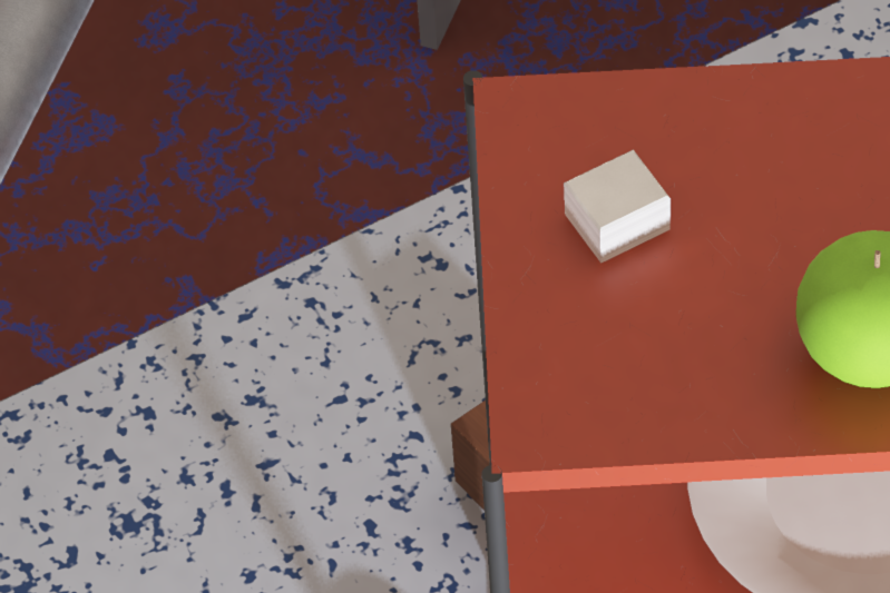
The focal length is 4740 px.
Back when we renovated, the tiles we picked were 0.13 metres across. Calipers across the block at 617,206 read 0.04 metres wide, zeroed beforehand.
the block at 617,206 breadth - 0.04 metres
